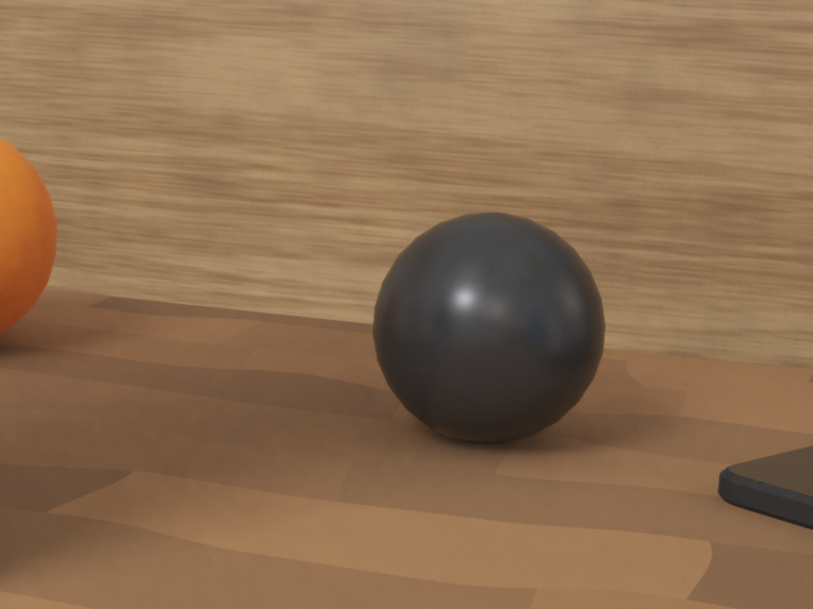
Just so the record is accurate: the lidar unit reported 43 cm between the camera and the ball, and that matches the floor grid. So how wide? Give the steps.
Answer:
Depth = 43.0 cm, as given
Edge pixels: (373, 327), (605, 327)
Apparent size = 605 − 373 = 232 px
Focal length ≈ 1540 px
Physical size = depth × apparent size ÷ focal length = 43.0 × 232 ÷ 1540 = 6.5 cm
